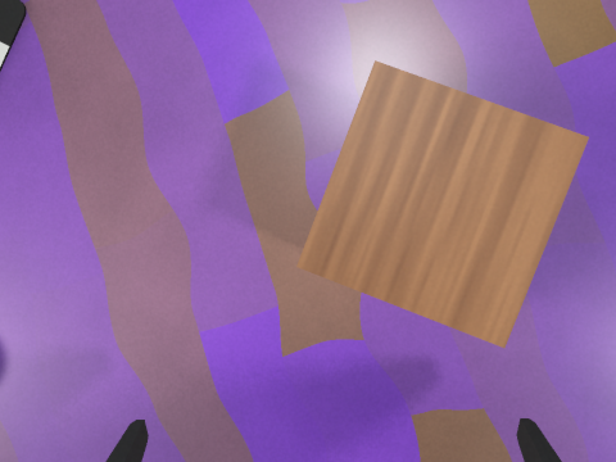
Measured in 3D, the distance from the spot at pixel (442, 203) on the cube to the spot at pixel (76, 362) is 10.5 centimetres.
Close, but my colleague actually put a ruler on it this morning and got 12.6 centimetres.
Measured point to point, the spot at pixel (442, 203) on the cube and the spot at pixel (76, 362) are 12.6 centimetres apart.
